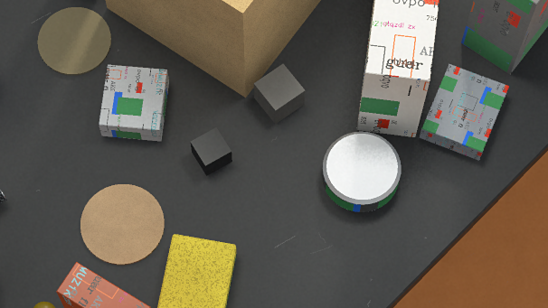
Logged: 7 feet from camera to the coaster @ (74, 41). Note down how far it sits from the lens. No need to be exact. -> 7 feet
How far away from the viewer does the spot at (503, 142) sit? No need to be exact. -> ~7 feet
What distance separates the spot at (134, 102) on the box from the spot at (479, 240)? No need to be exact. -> ~3 feet
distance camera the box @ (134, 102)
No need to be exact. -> ~7 feet
